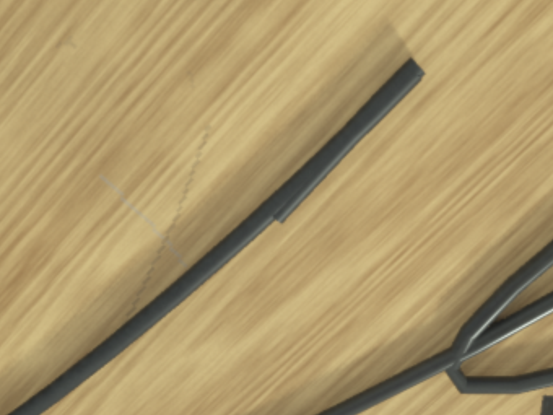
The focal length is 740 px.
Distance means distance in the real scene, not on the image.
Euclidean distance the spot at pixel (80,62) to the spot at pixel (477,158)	73 mm.
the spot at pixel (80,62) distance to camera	132 mm.
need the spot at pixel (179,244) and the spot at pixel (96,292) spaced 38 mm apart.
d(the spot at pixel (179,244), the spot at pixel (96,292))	19 mm.
